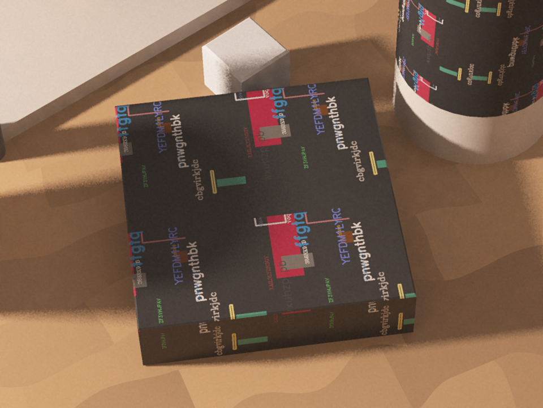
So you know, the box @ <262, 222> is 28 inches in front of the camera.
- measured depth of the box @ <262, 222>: 28 inches
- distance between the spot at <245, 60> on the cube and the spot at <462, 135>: 4.1 inches
